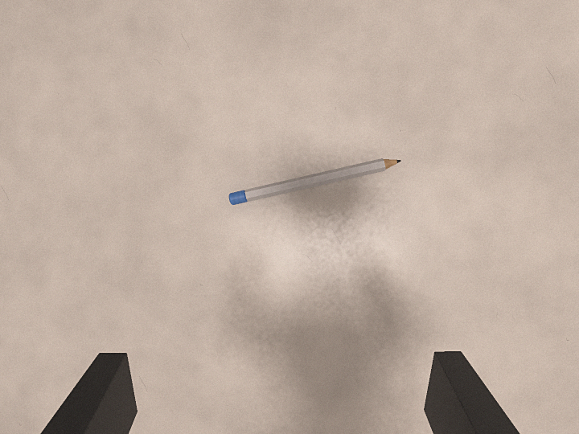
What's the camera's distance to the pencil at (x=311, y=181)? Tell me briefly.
Approximately 28.1 cm.

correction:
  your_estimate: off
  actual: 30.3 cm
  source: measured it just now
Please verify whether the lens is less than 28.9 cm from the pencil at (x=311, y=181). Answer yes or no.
no

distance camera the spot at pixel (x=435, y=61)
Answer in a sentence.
The camera is 30.3 cm from the spot at pixel (x=435, y=61).

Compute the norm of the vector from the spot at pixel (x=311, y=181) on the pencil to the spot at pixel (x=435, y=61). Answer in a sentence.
It comes to 13 cm.

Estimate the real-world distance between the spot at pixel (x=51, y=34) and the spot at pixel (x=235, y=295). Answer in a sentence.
I get 26.3 cm.

